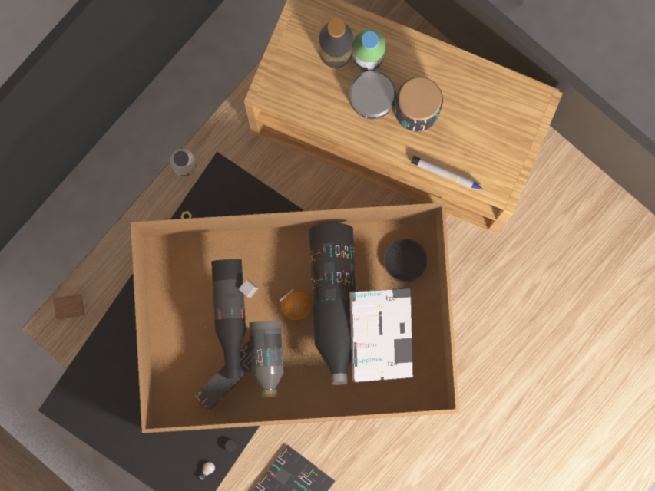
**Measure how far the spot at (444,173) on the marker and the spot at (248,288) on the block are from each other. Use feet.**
1.6ft

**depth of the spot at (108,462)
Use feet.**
15.5ft

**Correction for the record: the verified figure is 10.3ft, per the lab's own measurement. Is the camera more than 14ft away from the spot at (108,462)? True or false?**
False

